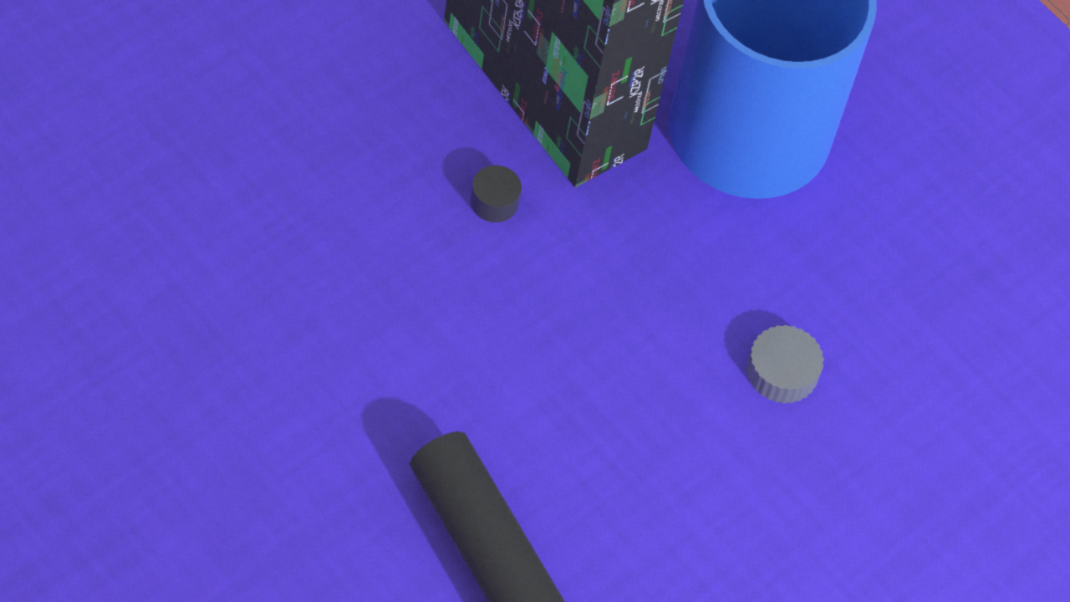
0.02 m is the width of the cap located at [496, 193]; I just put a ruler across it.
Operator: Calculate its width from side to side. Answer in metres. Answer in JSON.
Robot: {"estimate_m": 0.02}
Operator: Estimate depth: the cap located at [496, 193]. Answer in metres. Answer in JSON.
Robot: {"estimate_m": 1.2}
